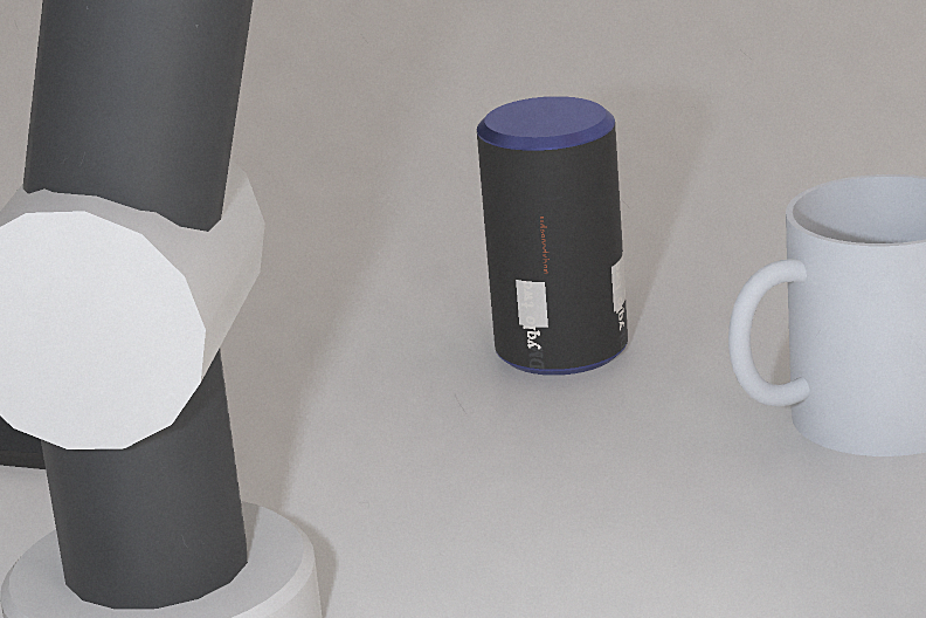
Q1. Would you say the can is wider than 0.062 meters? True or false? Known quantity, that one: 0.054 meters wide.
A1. False

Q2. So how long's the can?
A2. 0.11 meters

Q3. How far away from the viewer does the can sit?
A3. 1.031 meters

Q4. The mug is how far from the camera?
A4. 0.955 meters

